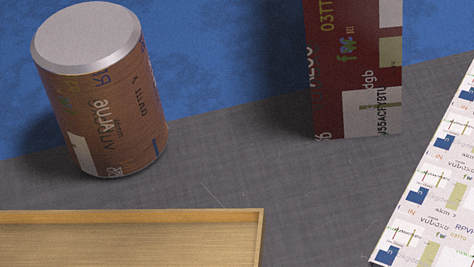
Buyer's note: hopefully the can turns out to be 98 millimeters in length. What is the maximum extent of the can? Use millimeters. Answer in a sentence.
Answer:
It's about 126 millimeters long.
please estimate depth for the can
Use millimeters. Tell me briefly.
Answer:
557 millimeters, roughly.
